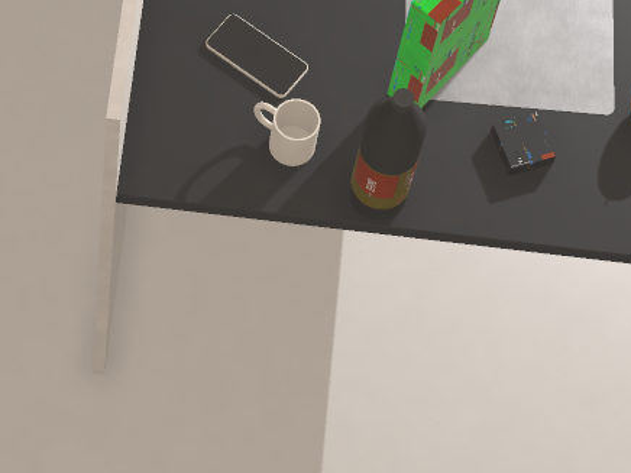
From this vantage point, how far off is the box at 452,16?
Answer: about 3.66 meters
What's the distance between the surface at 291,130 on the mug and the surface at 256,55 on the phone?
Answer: about 0.14 meters
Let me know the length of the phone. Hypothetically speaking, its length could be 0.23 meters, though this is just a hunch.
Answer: about 0.15 meters
